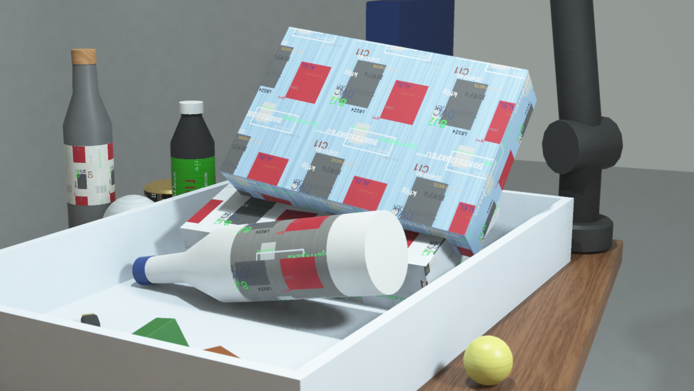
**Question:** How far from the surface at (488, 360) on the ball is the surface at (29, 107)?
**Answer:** About 121 inches apart.

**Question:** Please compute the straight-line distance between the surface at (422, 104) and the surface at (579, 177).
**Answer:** approx 10.4 inches

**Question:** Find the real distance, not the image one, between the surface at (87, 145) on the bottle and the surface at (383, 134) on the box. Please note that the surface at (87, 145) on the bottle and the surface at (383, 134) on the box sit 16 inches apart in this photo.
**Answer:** 16 inches, going by the figure you gave.

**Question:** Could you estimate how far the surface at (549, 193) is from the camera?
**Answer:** 184.6 inches.

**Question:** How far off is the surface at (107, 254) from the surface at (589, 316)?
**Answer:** Straight line: 19 inches.

